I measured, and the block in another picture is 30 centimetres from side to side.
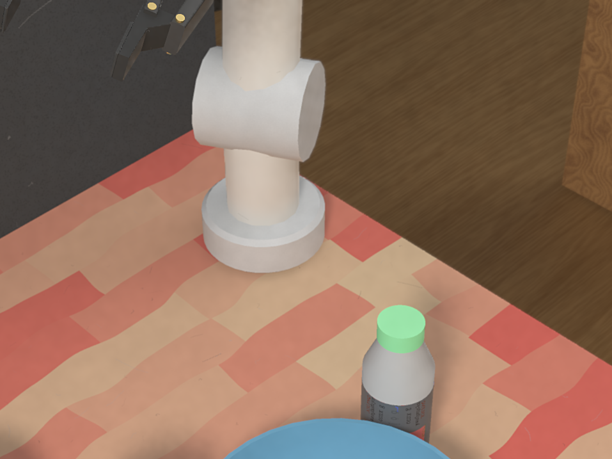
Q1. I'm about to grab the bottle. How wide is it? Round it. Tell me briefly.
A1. About 5 centimetres across.

